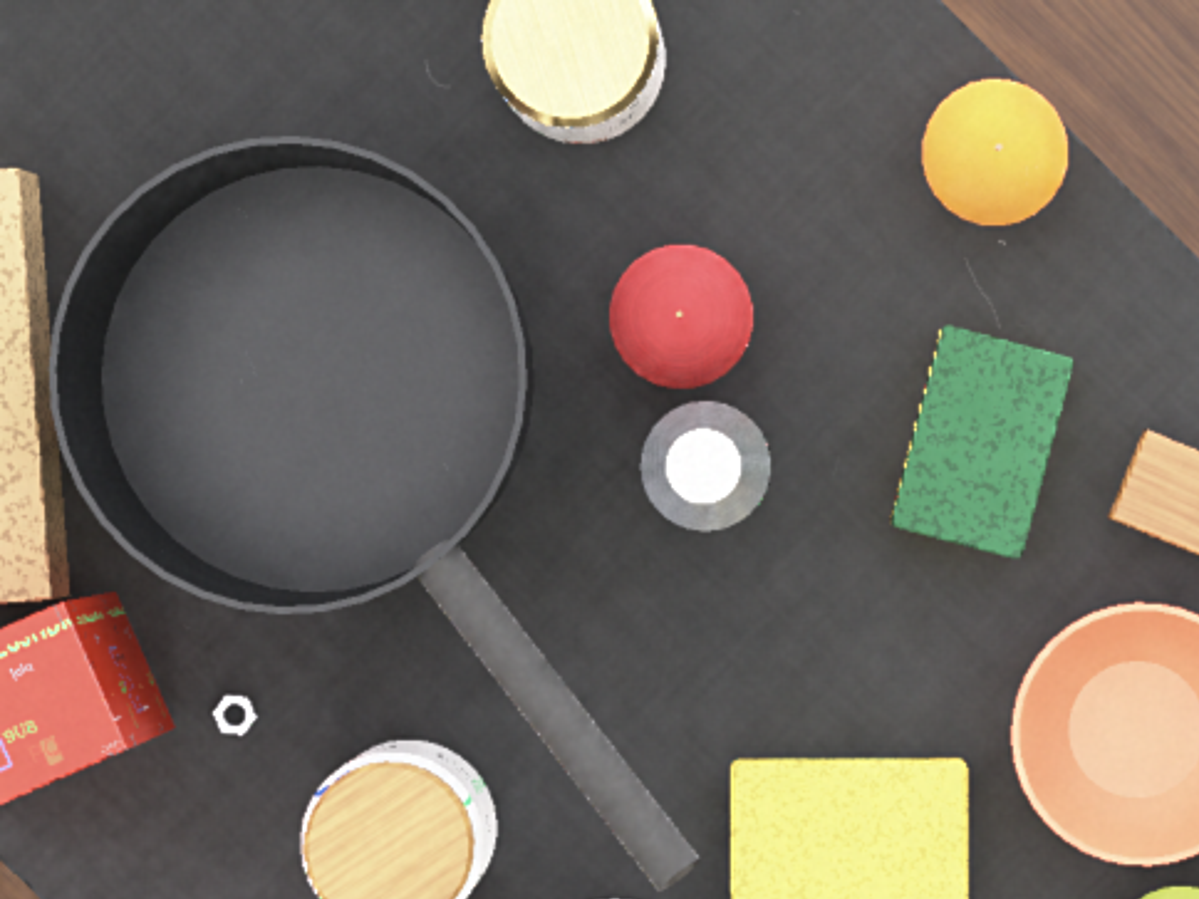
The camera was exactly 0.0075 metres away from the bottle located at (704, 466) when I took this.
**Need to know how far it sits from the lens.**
It looks closer to 1.95 metres, so I'd double-check that 0.0075 metres.

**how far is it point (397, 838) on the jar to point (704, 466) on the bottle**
0.21 metres

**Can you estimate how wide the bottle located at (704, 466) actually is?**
0.05 metres

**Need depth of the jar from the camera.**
2.01 metres

